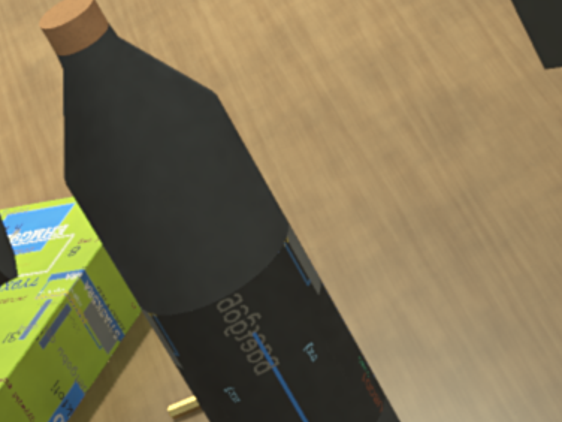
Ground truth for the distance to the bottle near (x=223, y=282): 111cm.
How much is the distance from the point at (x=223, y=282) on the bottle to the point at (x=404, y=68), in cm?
45cm

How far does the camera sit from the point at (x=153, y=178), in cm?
108cm

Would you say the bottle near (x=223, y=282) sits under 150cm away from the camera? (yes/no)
Yes

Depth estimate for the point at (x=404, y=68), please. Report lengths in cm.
154cm

